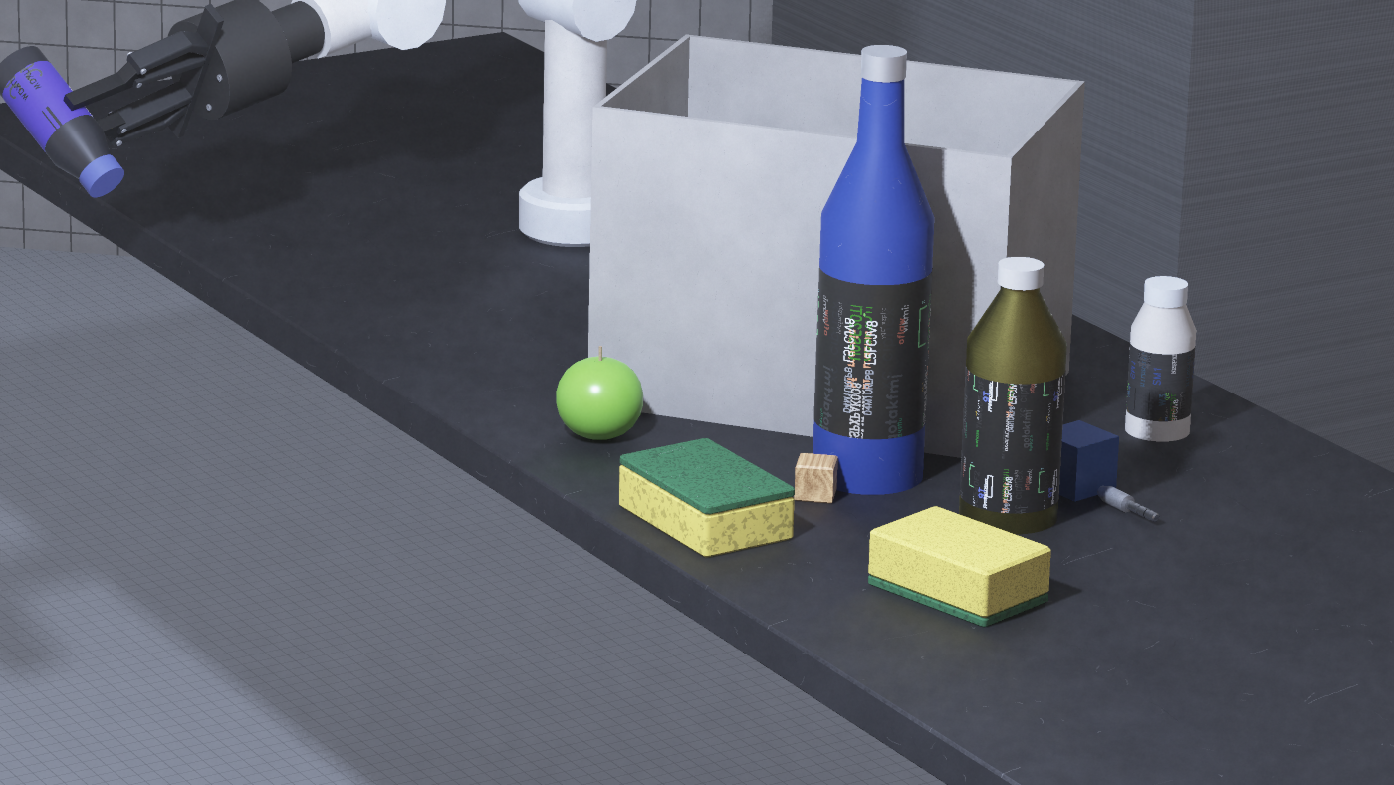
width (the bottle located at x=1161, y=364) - 5 centimetres
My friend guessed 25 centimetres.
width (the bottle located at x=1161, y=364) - 5 centimetres
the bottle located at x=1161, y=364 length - 12 centimetres
